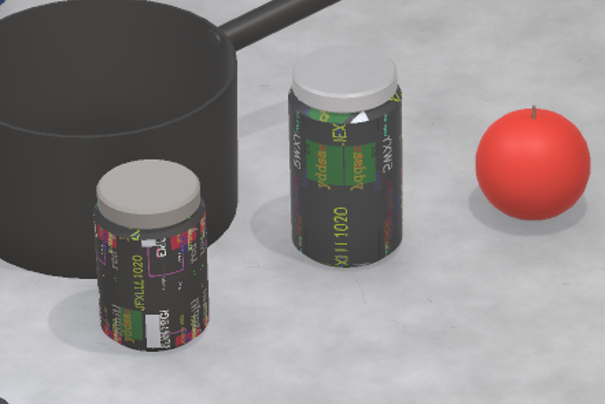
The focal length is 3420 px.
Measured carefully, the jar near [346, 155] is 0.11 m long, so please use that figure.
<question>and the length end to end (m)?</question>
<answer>0.11 m.</answer>
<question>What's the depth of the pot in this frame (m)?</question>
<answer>1.81 m.</answer>
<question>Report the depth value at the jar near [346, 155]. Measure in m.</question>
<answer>1.67 m.</answer>
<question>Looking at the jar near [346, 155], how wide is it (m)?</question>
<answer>0.05 m.</answer>
